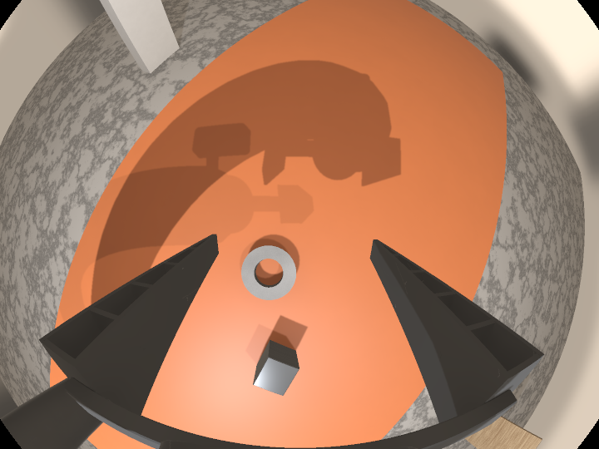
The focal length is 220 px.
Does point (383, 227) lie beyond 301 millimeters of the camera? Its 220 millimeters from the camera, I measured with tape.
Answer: no
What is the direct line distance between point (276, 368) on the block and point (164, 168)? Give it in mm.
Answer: around 228 millimeters
